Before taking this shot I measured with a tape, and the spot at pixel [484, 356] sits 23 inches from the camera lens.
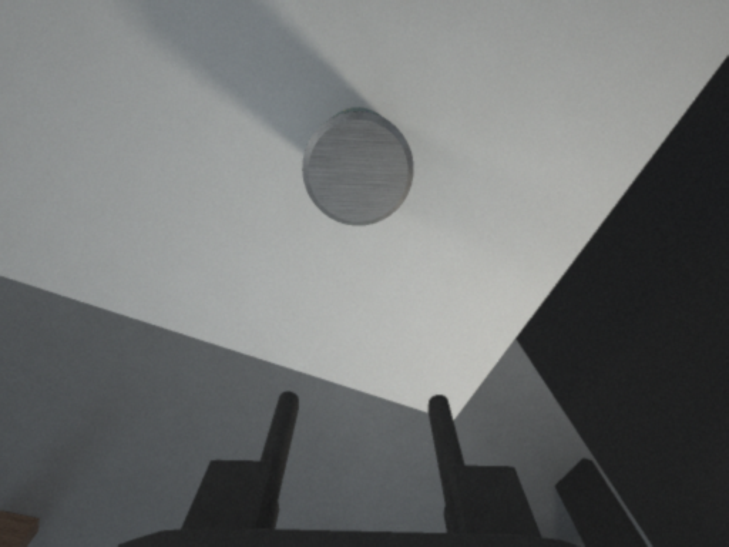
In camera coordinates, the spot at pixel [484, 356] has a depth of 23 inches.
